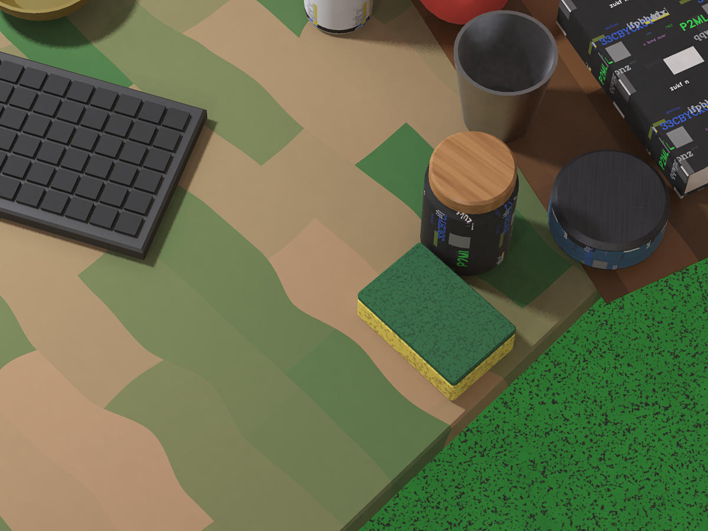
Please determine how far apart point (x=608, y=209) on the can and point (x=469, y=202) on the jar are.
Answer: around 0.13 meters
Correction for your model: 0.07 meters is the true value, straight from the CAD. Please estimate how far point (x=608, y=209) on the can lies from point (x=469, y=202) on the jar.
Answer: 0.07 meters
